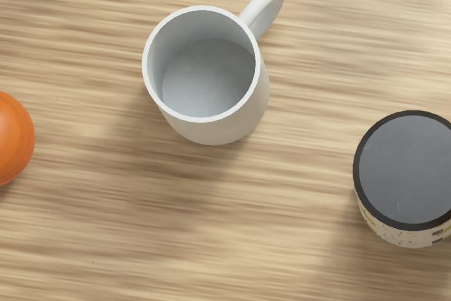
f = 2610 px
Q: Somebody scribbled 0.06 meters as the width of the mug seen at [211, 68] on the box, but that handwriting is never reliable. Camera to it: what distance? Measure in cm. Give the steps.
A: True size: about 7.6 cm
Opposite edges: (144, 49), (266, 68)
Size in pixels = sqrt((266 - 144)^2 + (68 - 49)^2) = 123 px
Distance = focal length * true size / size in pixels = 2610 * 7.6 / 123 = 161.3 cm
